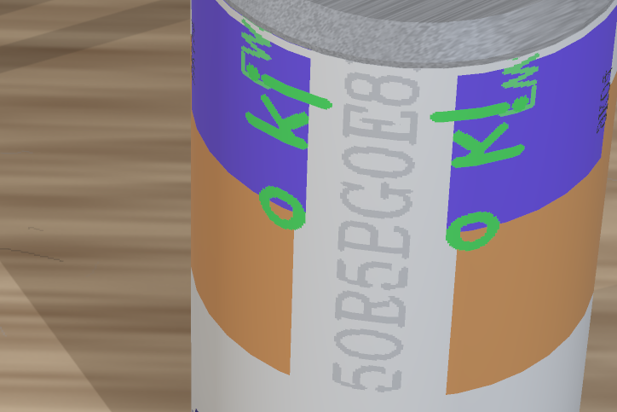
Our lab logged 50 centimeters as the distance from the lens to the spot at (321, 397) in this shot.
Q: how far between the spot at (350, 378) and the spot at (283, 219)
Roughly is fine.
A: approx. 3 centimeters
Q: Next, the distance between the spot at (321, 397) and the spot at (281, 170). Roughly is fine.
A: approx. 5 centimeters
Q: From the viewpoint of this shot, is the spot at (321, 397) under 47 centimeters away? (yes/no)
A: no
